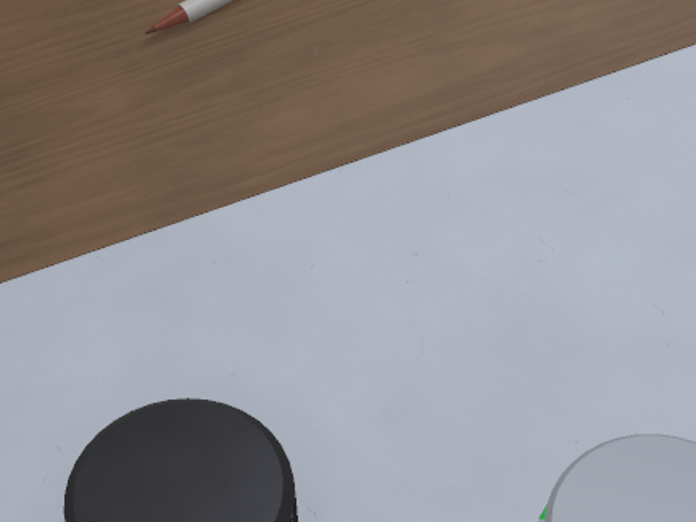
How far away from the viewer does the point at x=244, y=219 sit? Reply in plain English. The camera is 30.6 inches from the point at x=244, y=219.
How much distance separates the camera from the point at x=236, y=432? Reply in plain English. The camera is 26.3 inches from the point at x=236, y=432.
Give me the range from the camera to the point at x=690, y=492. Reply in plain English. About 20.8 inches.
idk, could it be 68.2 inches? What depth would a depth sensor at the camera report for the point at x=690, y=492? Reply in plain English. It's 20.8 inches away.
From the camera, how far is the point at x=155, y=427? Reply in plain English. Estimated at 26.4 inches.
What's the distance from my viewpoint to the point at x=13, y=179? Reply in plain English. Roughly 31.3 inches from the viewpoint.
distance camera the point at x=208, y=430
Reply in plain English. That's 26.3 inches.
